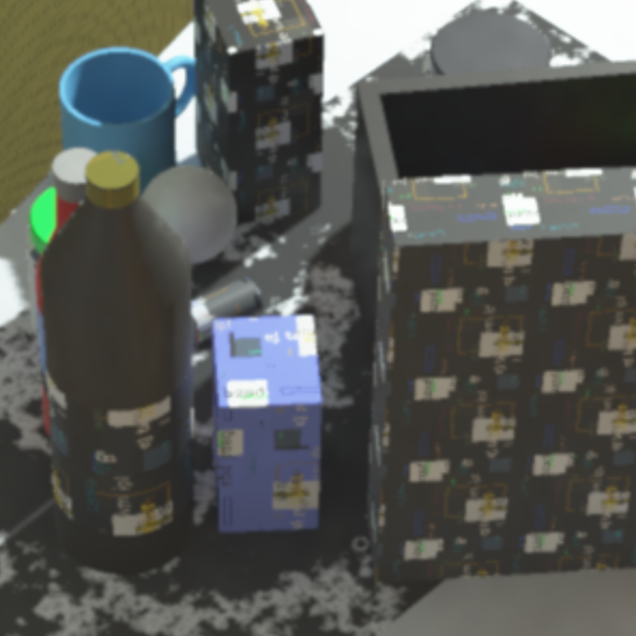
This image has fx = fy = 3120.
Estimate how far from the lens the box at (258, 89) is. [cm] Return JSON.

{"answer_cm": 207}

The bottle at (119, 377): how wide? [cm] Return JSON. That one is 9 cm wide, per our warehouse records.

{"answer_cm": 9}

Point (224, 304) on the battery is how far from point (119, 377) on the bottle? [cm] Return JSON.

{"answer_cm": 28}

